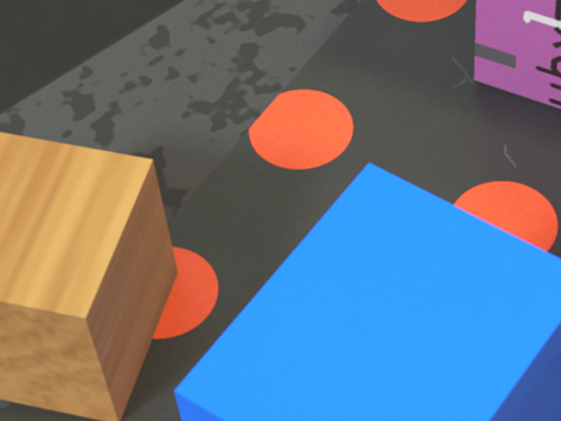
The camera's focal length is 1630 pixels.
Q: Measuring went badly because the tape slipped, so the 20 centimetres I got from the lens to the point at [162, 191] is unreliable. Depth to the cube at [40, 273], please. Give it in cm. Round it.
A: around 25 centimetres
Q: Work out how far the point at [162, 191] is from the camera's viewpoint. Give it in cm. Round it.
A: around 30 centimetres
